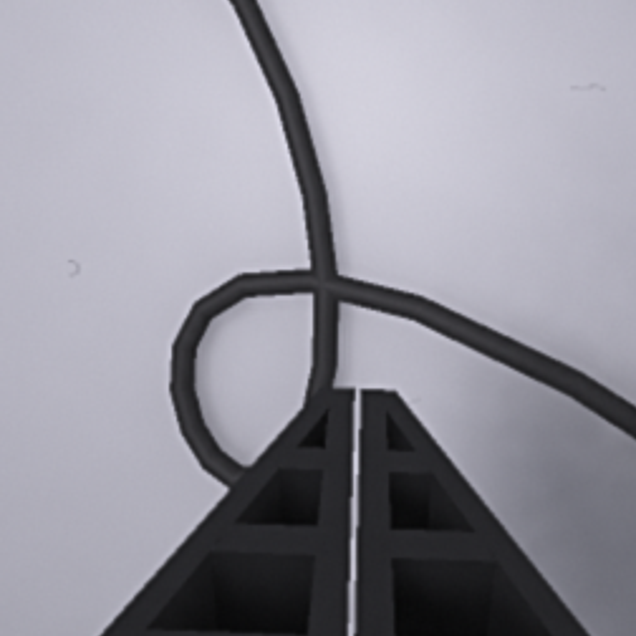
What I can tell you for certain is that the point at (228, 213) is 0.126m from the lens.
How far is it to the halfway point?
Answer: Going by the figure you gave, it's 0.063m.
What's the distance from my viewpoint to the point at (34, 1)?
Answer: That's 0.13m.
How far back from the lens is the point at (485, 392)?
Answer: That's 0.118m.
